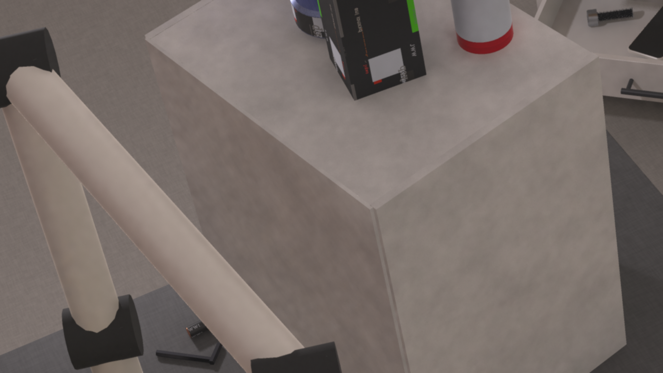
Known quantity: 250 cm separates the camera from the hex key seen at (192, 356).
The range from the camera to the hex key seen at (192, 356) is 250 cm.
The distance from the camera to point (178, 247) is 189 cm.
